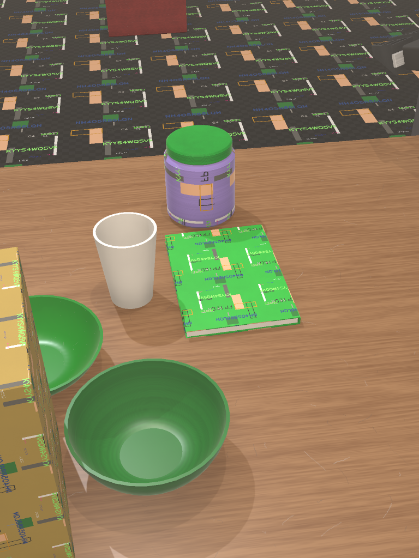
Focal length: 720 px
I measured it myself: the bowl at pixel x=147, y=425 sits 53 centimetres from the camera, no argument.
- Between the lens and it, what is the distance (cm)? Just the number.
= 53
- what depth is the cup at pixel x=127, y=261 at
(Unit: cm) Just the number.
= 60
